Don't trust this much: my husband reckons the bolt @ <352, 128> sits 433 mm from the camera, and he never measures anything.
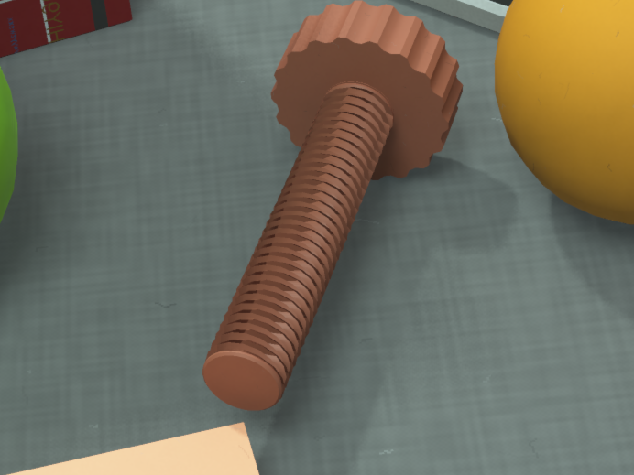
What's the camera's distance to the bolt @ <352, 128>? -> 440 mm
